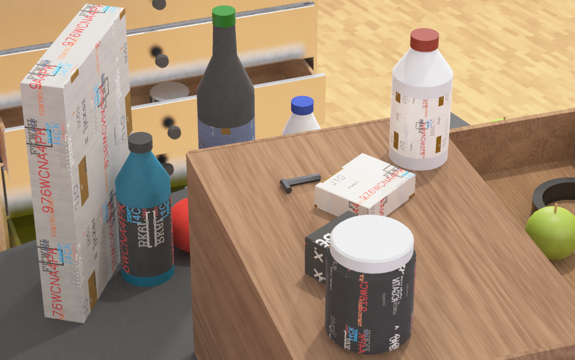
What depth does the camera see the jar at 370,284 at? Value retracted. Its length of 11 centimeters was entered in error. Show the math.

Physical size: about 12.5 cm
Edge pixels: (367, 354), (372, 215)
Size in pixels = sqrt((372 - 367)^2 + (354 - 215)^2) = 139 px
Focal length: about 1510 px
Depth = focal length * physical size / size in pixels = 1510 * 12.5 / 139 = 135.8 cm
